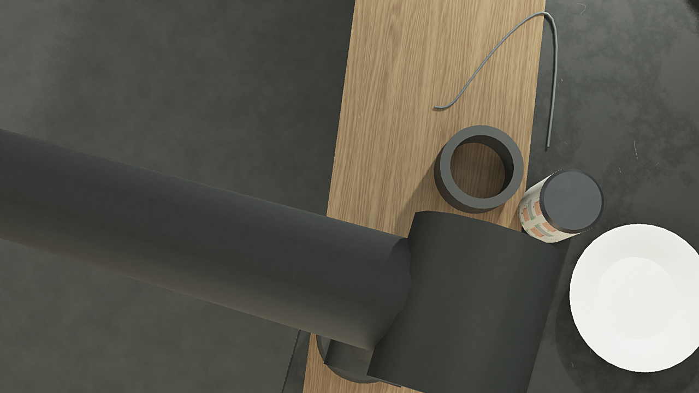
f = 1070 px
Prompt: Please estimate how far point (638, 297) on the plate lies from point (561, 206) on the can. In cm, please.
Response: ~18.8 cm

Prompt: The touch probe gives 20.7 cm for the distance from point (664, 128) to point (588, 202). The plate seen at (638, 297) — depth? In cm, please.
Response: ~130.3 cm

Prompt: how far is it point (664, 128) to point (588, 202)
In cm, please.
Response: 20.7 cm

